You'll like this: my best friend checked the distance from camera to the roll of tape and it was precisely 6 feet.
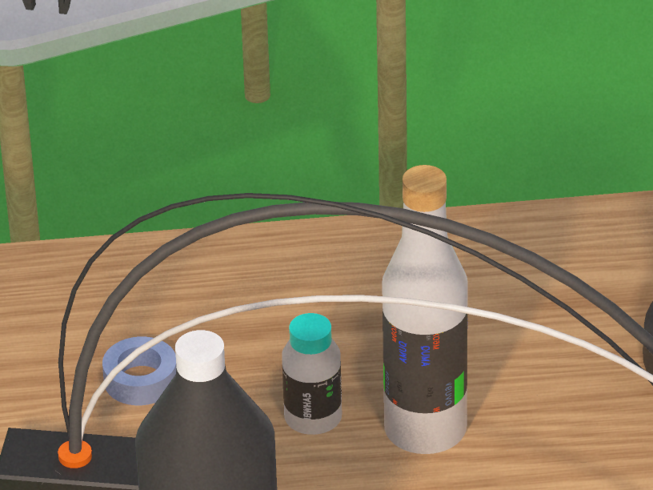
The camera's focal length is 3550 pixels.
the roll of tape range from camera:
6 feet
